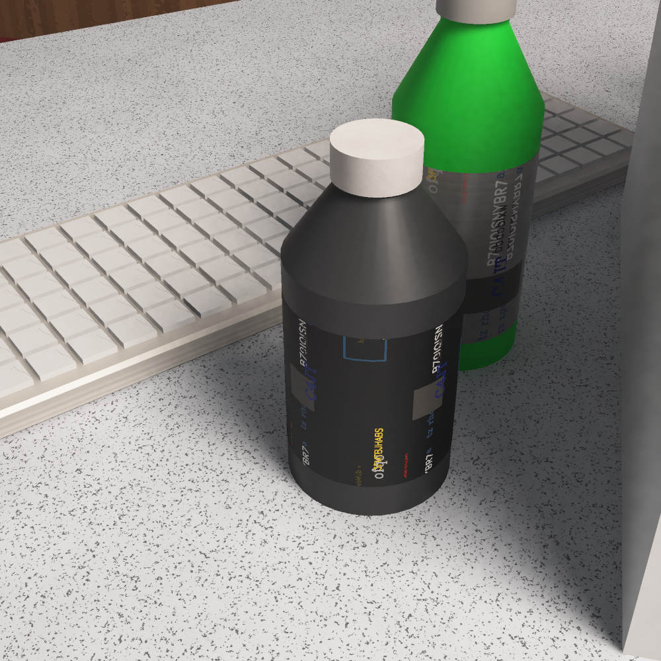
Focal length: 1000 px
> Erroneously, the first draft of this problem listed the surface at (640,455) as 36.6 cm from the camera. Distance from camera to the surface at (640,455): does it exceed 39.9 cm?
no
